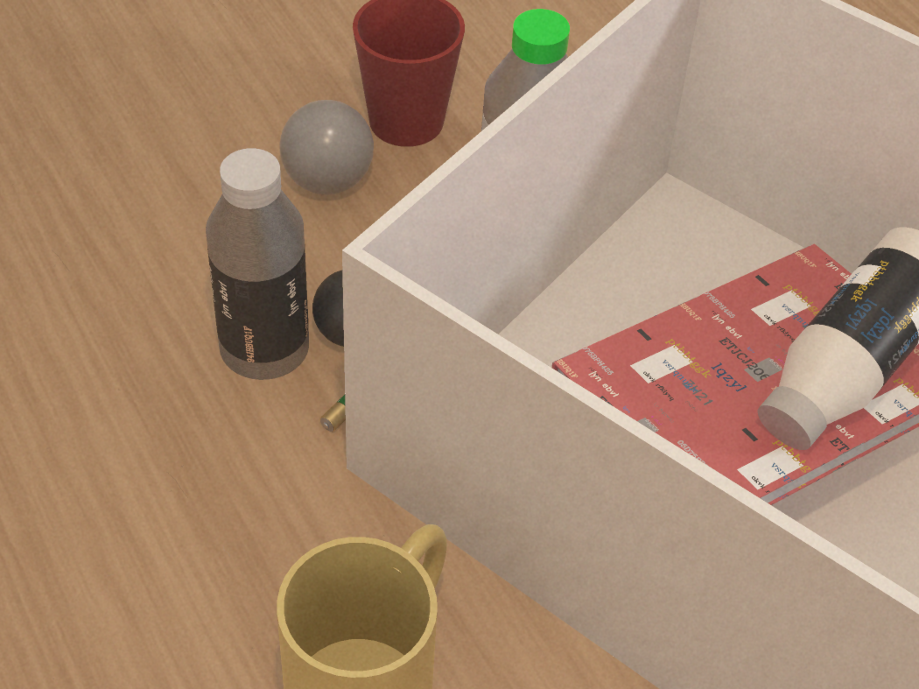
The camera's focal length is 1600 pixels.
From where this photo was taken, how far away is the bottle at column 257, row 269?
81.5 centimeters
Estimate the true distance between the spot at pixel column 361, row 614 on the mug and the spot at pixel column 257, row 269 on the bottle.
18.4 centimeters
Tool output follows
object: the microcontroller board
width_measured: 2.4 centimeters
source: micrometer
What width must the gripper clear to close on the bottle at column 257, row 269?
4.9 centimeters
